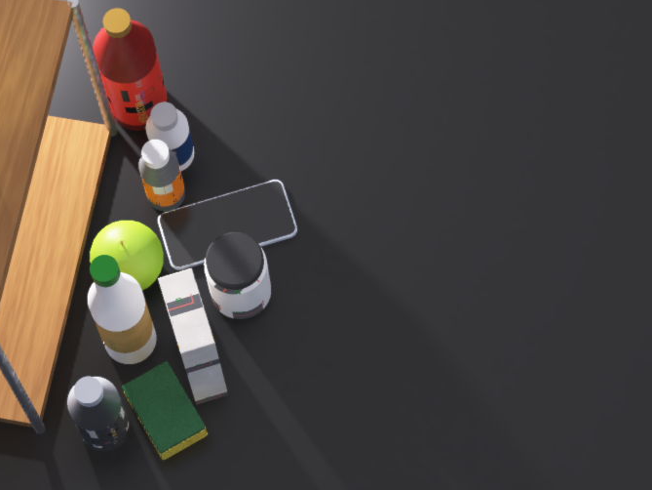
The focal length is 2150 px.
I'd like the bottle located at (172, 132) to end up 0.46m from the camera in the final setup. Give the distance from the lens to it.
about 2.43m
